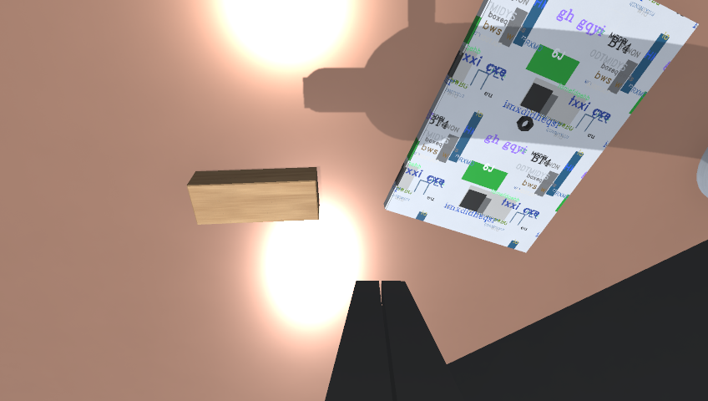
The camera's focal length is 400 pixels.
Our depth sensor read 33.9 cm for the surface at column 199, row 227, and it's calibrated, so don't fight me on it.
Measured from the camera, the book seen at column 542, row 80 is 27.7 cm away.
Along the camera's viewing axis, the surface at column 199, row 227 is 33.9 cm out.
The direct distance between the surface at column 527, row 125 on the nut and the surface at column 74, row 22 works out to 31.2 cm.
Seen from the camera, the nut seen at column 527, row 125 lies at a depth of 29.2 cm.
